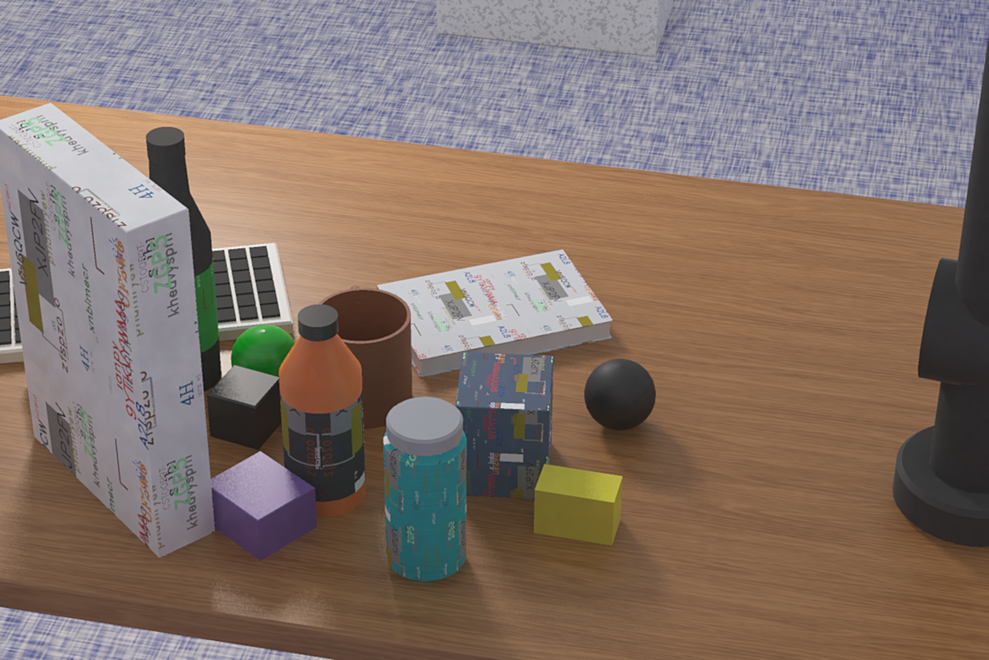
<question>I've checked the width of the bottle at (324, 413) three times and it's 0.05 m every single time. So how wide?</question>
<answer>0.05 m</answer>
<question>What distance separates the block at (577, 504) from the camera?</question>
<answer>Approx. 1.41 m</answer>
